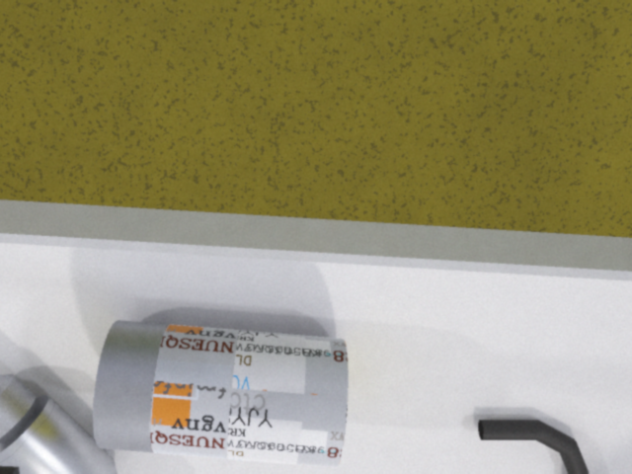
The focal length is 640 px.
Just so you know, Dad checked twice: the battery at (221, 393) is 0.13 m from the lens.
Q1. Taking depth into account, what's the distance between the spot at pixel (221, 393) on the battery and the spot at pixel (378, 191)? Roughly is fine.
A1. I get 0.6 m.

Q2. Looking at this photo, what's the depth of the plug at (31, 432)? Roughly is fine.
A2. Depth: 0.14 m.

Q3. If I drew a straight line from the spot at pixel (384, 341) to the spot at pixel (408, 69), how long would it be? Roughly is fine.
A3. It comes to 0.56 m.

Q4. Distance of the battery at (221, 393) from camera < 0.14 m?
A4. Yes.

